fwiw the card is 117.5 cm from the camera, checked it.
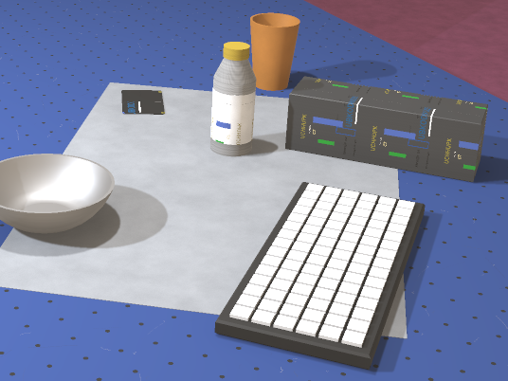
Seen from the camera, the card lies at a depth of 117.5 cm.
